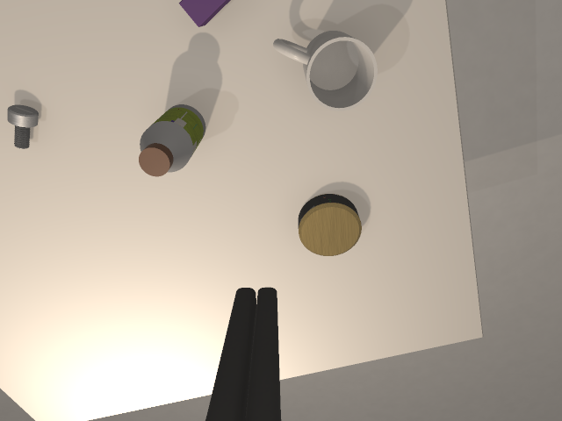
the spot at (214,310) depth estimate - 62 cm
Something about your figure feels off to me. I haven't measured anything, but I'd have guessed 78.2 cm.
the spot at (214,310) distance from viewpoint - 62 cm
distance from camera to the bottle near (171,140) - 37.4 cm
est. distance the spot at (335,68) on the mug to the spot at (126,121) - 26.3 cm
